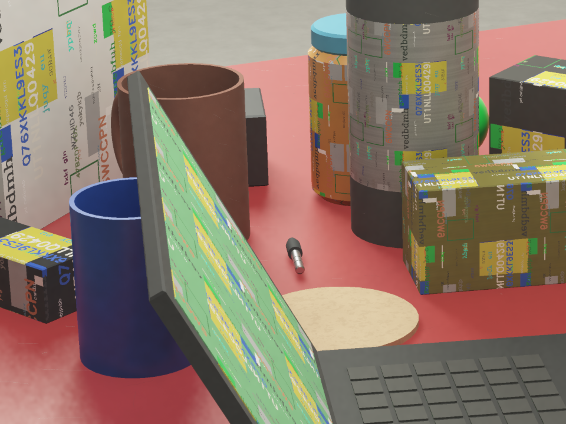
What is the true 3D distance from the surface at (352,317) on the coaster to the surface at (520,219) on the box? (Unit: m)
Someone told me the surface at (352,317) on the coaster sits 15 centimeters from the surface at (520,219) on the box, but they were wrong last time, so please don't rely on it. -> My estimate is 0.13 m.
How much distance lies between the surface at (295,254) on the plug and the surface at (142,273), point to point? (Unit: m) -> About 0.2 m.
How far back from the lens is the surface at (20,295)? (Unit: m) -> Looks like 1.33 m.
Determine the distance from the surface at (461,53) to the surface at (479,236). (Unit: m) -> I get 0.13 m.
